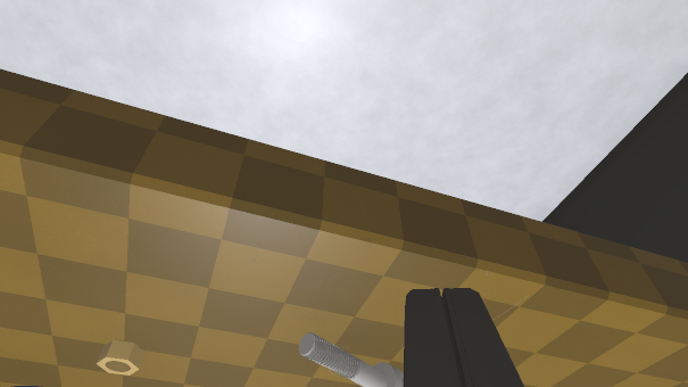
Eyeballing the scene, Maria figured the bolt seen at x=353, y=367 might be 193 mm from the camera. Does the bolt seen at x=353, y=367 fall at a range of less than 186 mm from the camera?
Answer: Yes.
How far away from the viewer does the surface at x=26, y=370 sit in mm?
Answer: 173
